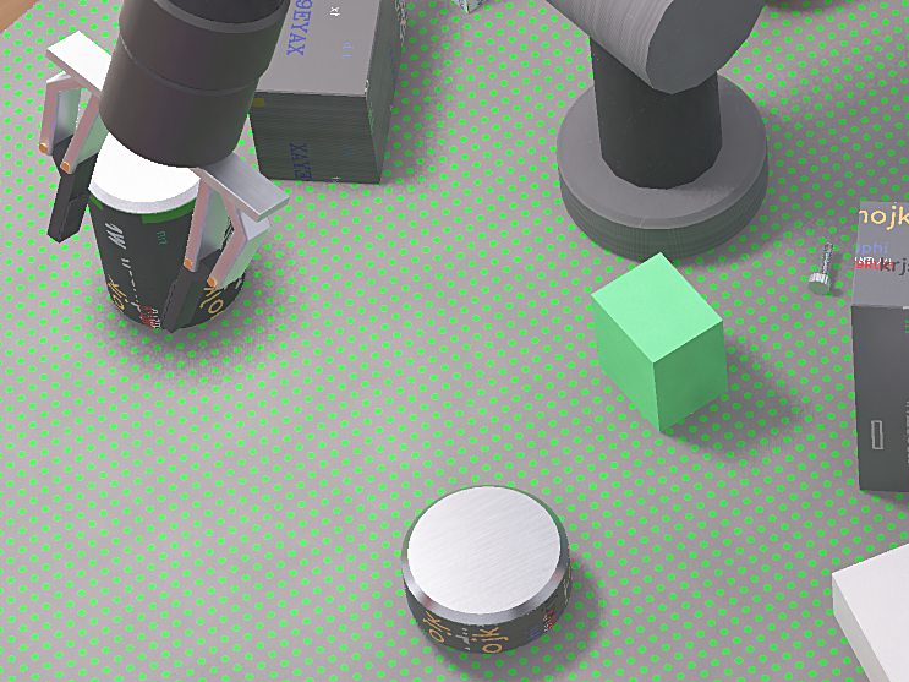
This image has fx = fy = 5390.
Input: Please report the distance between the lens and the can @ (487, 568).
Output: About 2.71 m
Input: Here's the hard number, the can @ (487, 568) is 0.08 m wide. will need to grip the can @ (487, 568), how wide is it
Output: 0.08 m
